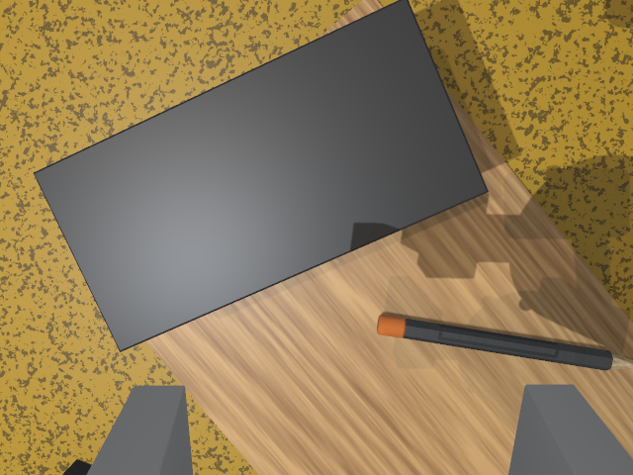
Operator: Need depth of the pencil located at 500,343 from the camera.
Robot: 0.3 m
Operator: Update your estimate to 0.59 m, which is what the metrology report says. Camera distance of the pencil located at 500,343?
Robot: 0.59 m
